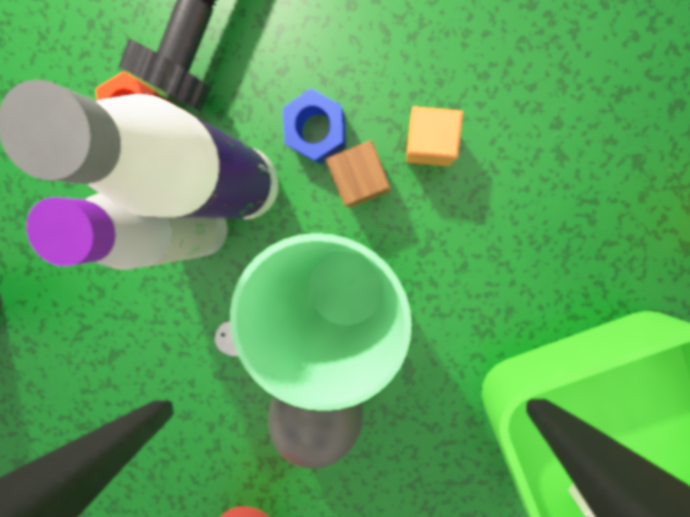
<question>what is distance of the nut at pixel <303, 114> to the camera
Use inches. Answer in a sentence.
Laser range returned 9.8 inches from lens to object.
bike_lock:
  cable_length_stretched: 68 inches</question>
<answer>The z-distance from the camera to the nut at pixel <303, 114> is 9.8 inches.</answer>
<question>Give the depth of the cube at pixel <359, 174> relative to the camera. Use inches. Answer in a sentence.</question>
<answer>Measured from the camera, the cube at pixel <359, 174> is 9 inches away.</answer>
